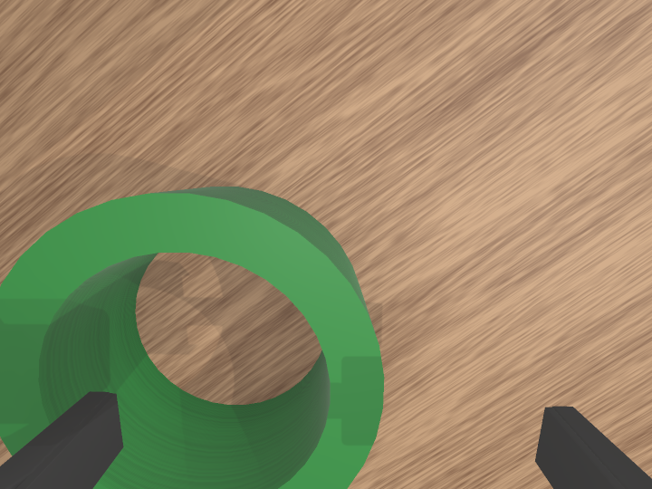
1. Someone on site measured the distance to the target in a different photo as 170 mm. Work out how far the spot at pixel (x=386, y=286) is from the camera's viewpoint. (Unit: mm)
approximately 137 mm
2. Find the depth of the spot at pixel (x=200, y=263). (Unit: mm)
approximately 135 mm
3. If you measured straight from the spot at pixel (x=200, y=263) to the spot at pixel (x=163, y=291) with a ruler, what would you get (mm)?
approximately 19 mm
